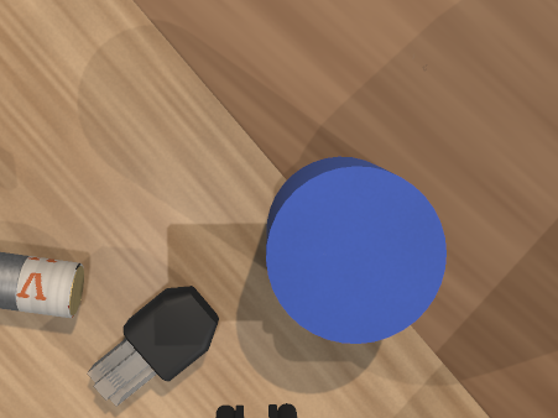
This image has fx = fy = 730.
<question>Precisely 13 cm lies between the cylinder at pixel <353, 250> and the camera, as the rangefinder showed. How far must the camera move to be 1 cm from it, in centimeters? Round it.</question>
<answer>12 cm.</answer>
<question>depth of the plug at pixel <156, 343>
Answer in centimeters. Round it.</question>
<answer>15 cm.</answer>
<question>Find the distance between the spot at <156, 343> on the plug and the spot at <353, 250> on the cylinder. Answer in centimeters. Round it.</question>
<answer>5 cm.</answer>
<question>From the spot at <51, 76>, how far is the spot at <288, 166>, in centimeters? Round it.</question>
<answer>5 cm.</answer>
